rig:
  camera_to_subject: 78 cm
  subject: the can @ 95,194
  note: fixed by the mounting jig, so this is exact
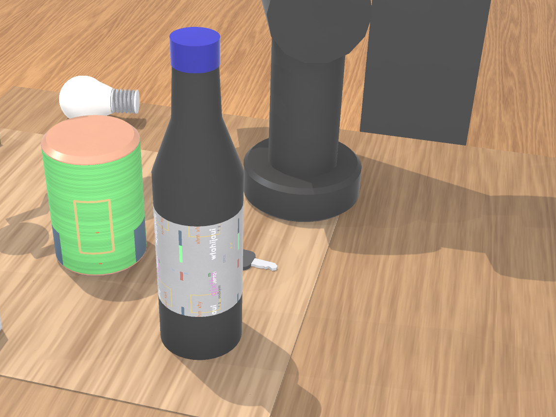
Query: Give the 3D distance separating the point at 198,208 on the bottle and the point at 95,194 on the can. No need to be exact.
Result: About 16 cm
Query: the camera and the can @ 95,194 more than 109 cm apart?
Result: No
